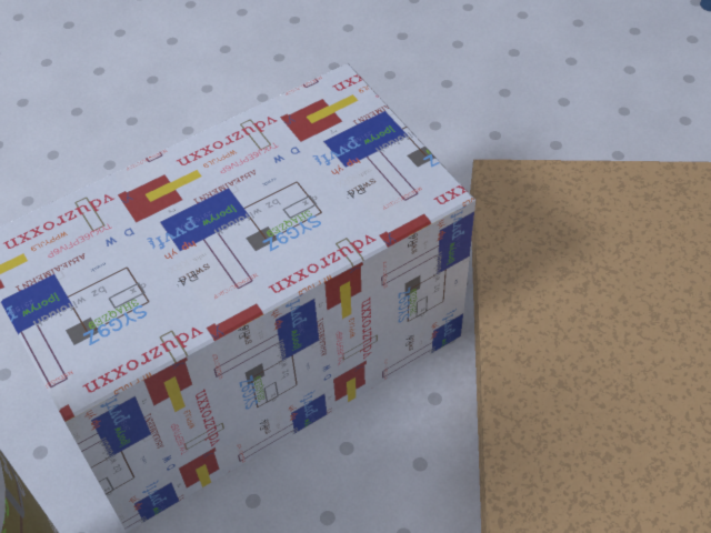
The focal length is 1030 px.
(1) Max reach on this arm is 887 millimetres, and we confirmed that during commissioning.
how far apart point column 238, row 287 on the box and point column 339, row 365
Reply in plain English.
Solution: 56 millimetres or so.
